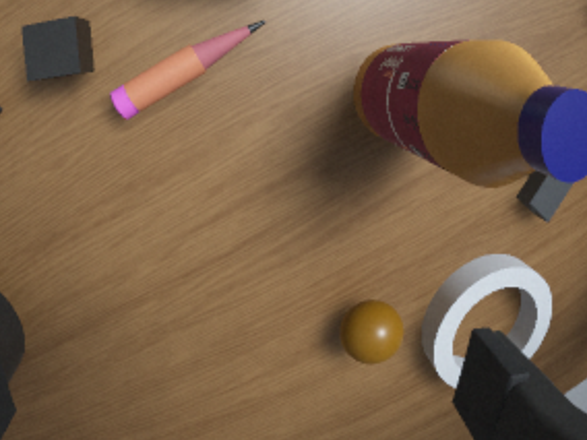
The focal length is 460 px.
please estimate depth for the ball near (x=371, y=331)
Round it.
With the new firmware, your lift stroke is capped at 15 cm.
28 cm
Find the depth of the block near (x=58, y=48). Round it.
20 cm
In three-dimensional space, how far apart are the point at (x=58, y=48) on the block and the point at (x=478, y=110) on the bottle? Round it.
20 cm
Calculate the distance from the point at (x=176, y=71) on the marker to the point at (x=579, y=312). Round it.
38 cm
